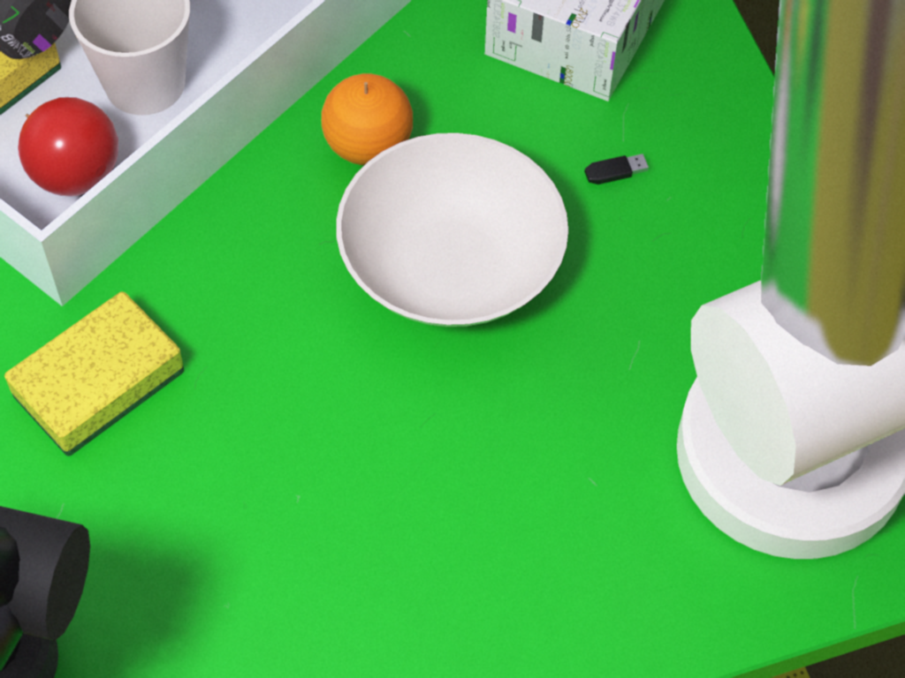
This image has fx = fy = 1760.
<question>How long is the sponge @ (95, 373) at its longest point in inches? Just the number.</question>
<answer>3.7</answer>
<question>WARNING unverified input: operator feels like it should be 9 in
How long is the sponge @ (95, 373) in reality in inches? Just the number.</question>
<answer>3.7</answer>
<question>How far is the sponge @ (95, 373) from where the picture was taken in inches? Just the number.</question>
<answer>42.7</answer>
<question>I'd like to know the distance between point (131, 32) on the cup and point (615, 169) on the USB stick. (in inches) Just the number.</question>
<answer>13.8</answer>
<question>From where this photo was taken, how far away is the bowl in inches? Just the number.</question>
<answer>46.3</answer>
